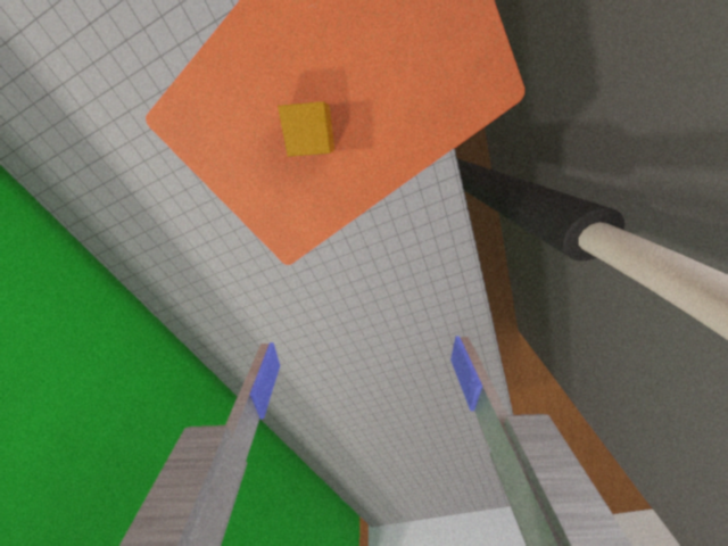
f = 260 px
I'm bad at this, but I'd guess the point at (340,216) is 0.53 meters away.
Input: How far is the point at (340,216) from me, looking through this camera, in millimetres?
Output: 415
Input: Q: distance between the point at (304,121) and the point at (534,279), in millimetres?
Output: 1127
